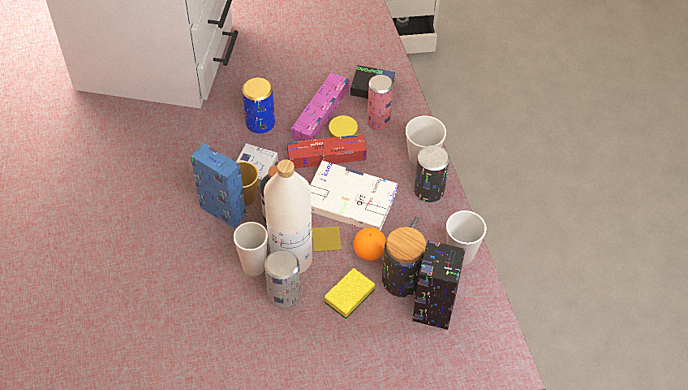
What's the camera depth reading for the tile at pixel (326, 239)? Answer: approx. 2.1m
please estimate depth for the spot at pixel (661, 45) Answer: approx. 3.27m
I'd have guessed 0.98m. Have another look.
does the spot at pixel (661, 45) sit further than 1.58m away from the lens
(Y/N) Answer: Y
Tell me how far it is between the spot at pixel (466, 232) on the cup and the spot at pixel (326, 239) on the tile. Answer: approx. 0.29m
